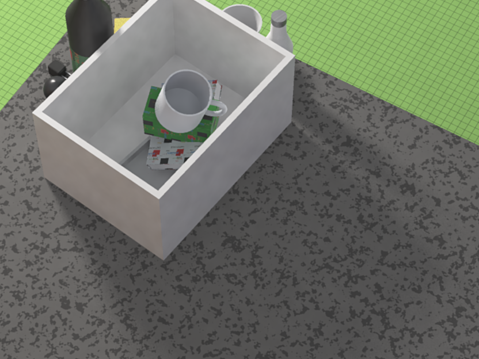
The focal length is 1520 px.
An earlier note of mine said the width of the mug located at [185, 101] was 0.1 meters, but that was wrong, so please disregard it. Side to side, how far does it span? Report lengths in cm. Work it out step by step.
Depth ~ 281.6 cm
Opposite edges: (156, 114), (210, 87)
Span in the image = sqrt((210 - 156)**2 + (114 - 87)**2) = 60 px
Physical span = depth * span in the image / focal length = 281.6 * 60 / 1520 = 11.1 cm
